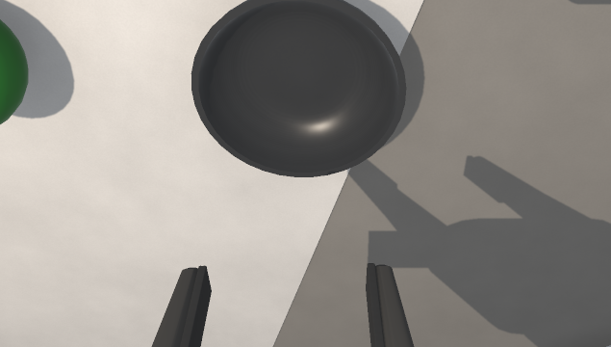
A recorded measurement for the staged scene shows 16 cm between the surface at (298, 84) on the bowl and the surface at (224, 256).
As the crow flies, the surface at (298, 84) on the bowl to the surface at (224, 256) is 16 cm.
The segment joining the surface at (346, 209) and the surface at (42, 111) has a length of 19 cm.
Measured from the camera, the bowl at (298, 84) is 29 cm away.
